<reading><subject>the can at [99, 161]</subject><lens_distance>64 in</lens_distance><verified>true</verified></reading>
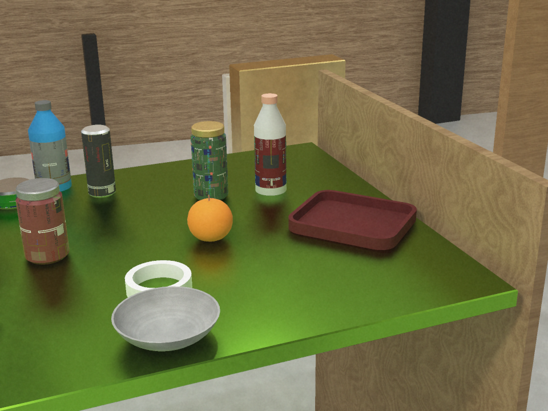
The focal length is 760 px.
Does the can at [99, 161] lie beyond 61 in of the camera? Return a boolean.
true
